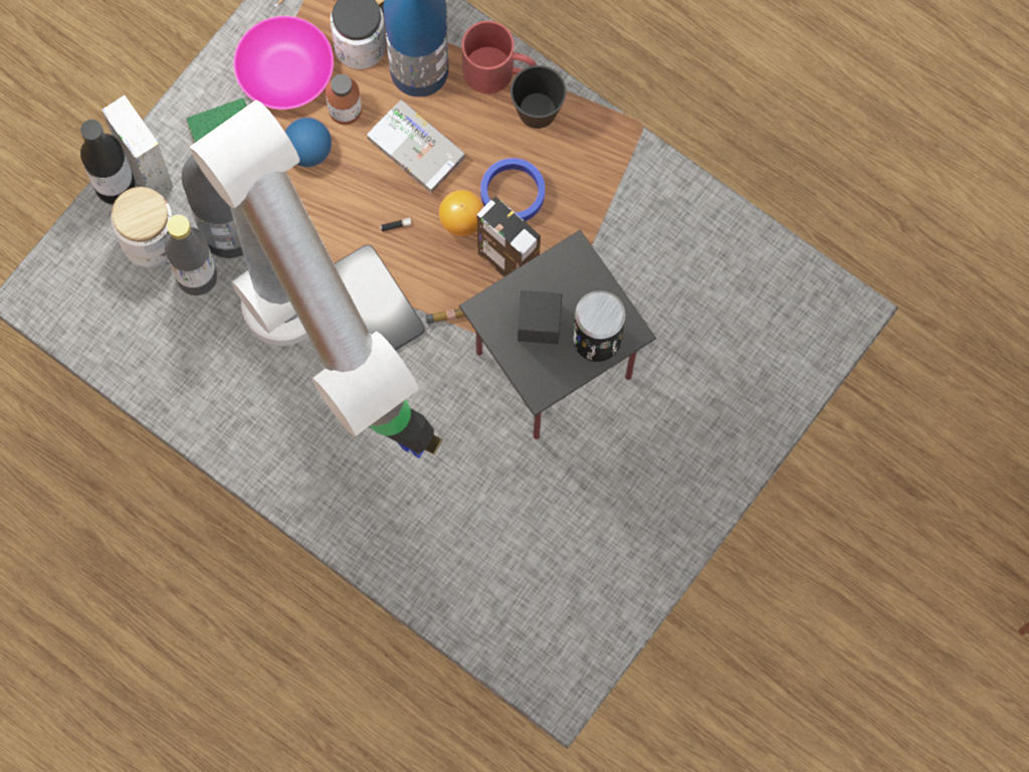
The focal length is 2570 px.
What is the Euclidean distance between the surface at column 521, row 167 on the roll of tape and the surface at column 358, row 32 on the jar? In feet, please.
1 ft

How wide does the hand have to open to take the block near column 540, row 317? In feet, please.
0.2 ft

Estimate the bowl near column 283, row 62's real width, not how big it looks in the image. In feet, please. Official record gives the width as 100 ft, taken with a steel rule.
It looks closer to 0.5 ft, so I'd double-check that 100 ft.

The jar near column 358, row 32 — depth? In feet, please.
12.2 ft

